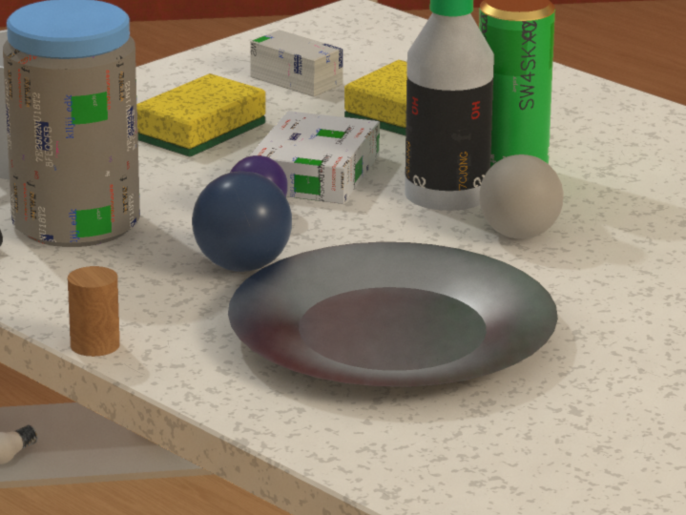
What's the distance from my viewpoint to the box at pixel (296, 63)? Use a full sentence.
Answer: The range from the camera to the box at pixel (296, 63) is 2.04 m.
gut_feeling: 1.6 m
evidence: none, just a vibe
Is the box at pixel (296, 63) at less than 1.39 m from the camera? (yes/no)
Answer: No
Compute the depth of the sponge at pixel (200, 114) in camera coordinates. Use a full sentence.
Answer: Measured from the camera, the sponge at pixel (200, 114) is 1.93 m away.
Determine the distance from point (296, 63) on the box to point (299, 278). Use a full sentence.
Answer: The straight-line distance between point (296, 63) on the box and point (299, 278) is 0.37 m.
